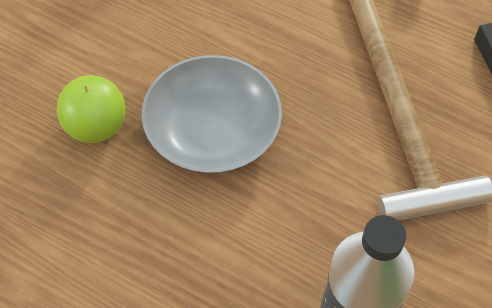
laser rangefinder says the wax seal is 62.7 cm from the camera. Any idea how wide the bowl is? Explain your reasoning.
Distance ≈ 86.3 cm
Opposite edges: (142, 113), (281, 113)
Span in pixels = 281 - 142 = 139 px
Focal length ≈ 850 px
Real span = distance × span in pixels / focal length = 86.3 × 139 / 850 = 14.1 cm
